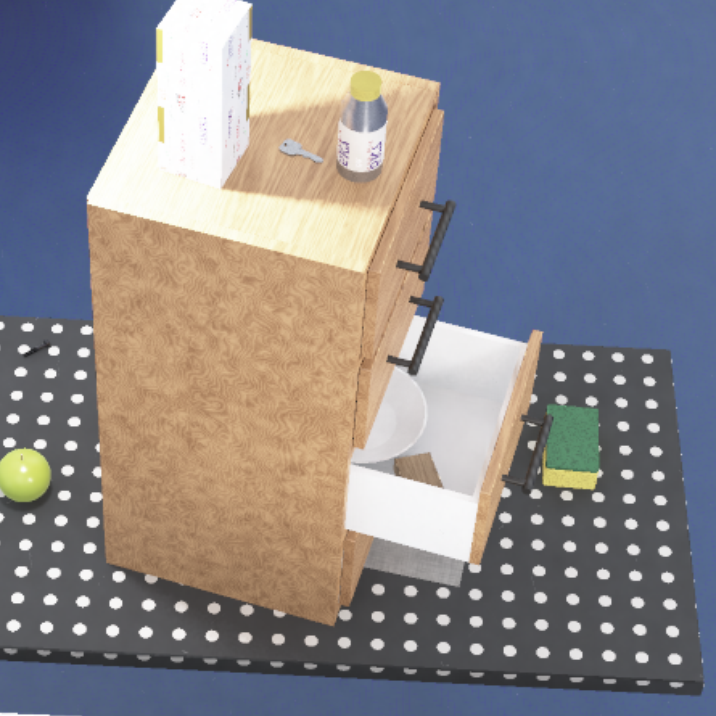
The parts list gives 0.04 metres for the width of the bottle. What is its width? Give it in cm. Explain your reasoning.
Physical size = 4.0 cm (from the question)
Answer: 4.0 cm
